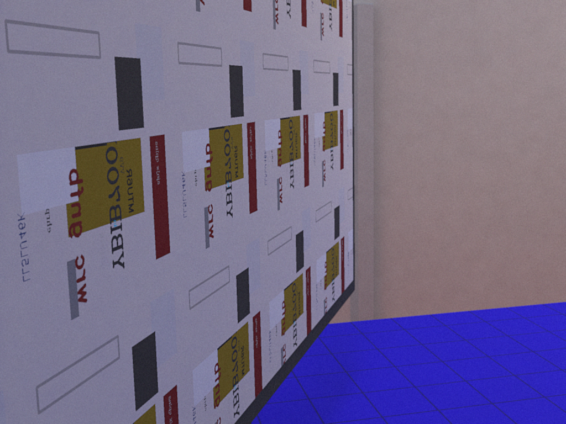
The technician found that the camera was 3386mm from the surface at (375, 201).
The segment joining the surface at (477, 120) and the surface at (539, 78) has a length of 306mm.
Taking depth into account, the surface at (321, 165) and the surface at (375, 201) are 2829mm apart.
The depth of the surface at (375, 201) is 3386mm.
